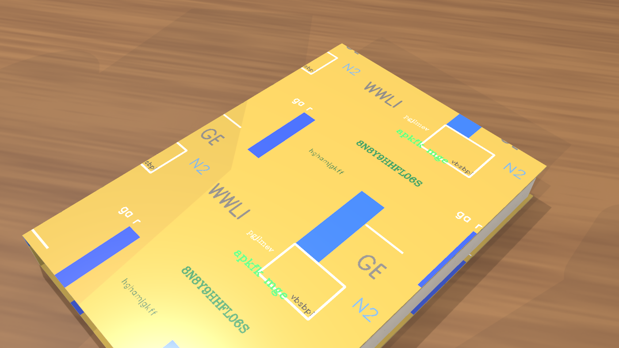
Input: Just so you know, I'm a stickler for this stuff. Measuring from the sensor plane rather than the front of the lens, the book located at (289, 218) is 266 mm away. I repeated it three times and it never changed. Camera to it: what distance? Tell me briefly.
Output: The book located at (289, 218) is at a depth of 266 mm.
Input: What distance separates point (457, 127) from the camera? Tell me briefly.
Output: The camera is separated from point (457, 127) by 306 mm.
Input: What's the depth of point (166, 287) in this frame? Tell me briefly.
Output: The distance between the lens and point (166, 287) is 242 mm.
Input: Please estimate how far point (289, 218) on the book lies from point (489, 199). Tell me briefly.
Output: Going straight from point (289, 218) on the book to point (489, 199) covers 92 mm.
